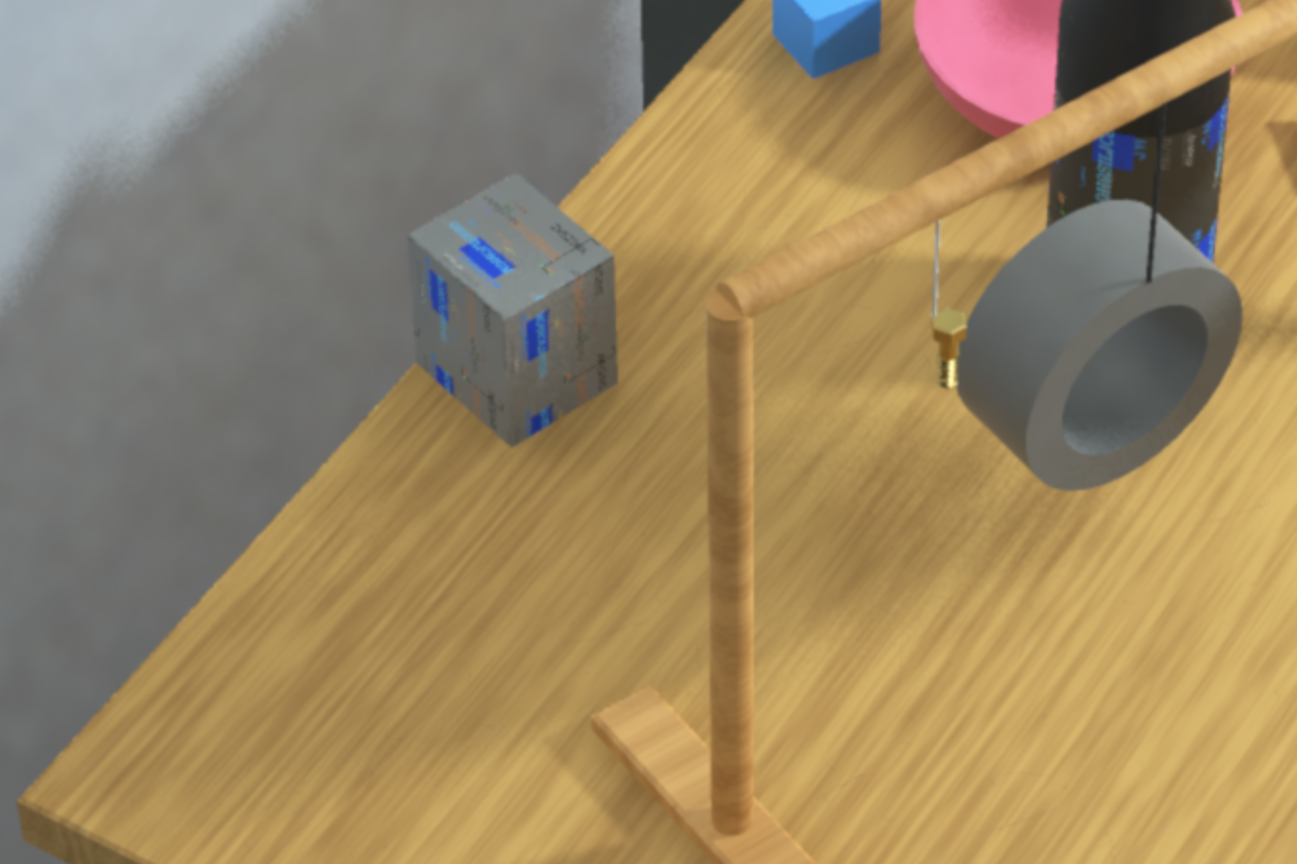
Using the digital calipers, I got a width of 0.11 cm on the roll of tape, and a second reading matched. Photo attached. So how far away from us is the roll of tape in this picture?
1.88 m.
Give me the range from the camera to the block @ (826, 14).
2.23 m.
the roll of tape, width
I think there's been a mix-up: it looks like 0.11 m, not 0.11 cm.
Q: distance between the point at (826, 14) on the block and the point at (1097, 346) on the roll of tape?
0.4 m.
